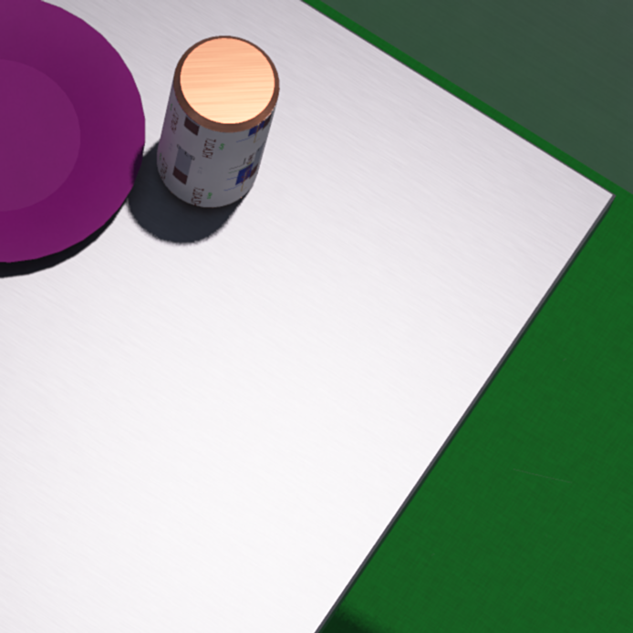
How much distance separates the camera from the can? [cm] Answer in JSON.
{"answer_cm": 265}
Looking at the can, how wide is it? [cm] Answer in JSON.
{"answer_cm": 7}
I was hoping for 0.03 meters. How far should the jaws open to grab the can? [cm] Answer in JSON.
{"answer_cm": 7}
